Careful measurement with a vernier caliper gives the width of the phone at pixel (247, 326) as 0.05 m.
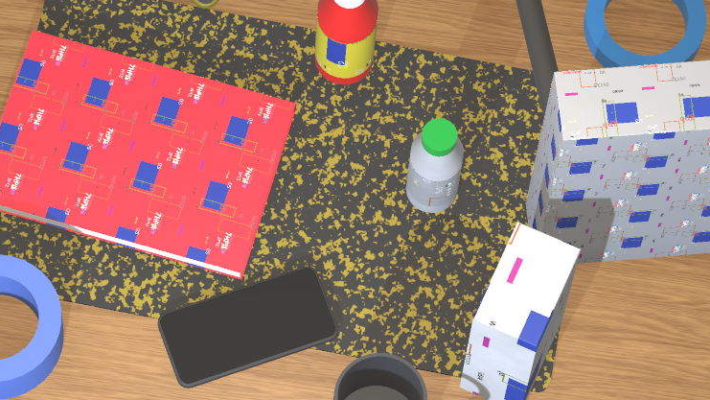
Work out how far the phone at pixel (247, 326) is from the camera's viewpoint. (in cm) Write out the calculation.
Actual size = 5.0 cm (given)
Edge pixels: (235, 289), (260, 363)
Apparent size = sqrt((260 - 235)**2 + (363 - 289)**2) = 78 px
Focal length ~ 3610 px
Depth = focal length * actual size / apparent size = 3610 * 5.0 / 78 = 231.4 cm
